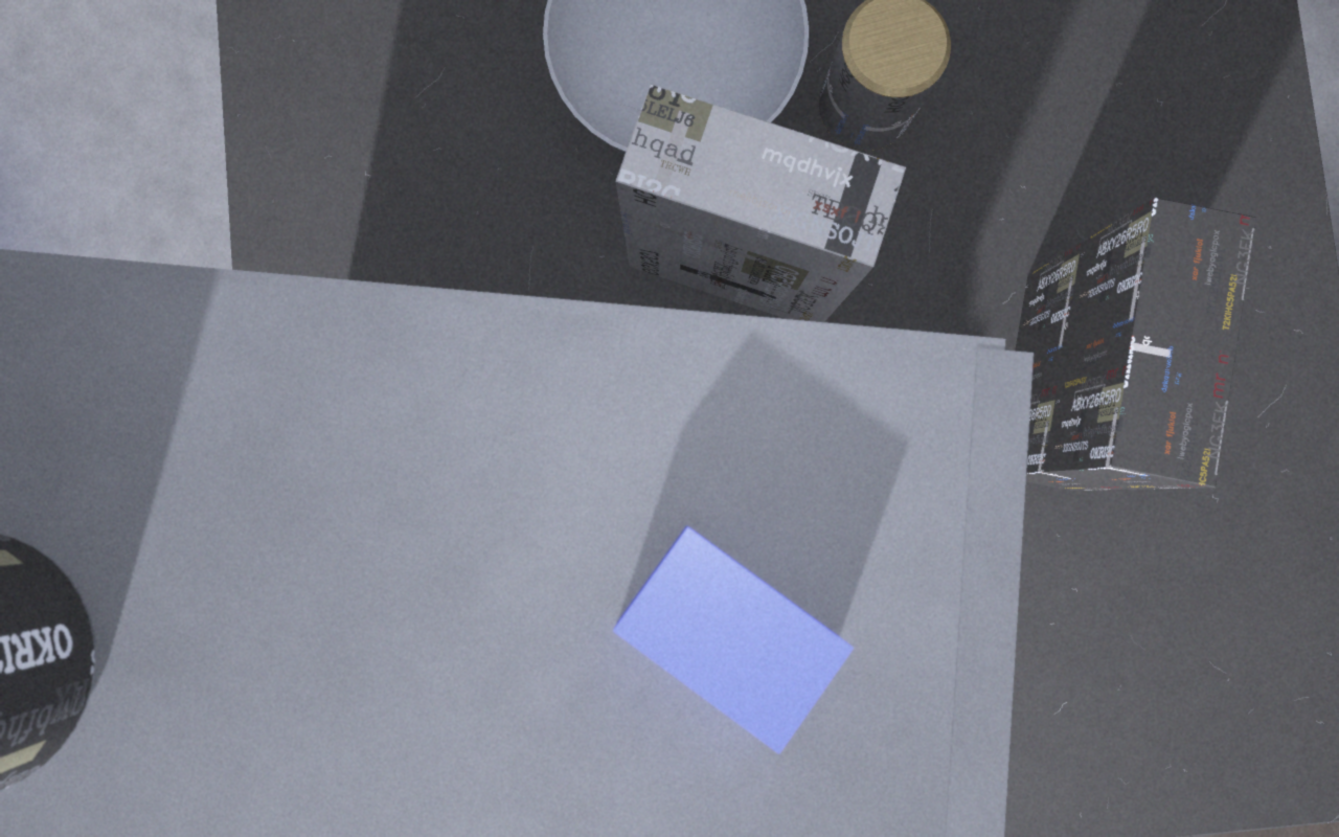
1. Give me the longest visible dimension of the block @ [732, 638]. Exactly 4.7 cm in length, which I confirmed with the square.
4.7 cm
